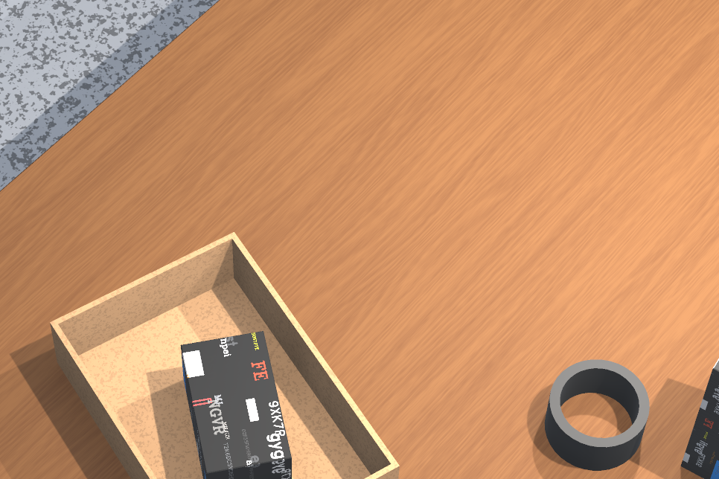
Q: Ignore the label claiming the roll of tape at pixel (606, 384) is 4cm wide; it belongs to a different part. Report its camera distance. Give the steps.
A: Real size ≈ 9.4 cm
Endpoints: (548, 401), (644, 428)
Size in the image = sqrt((644 - 548)^2 + (428 - 401)^2) = 100 px
Focal length ≈ 2140 px
Depth = focal length * real size / size in the image = 2140 * 9.4 / 100 = 201.2 cm
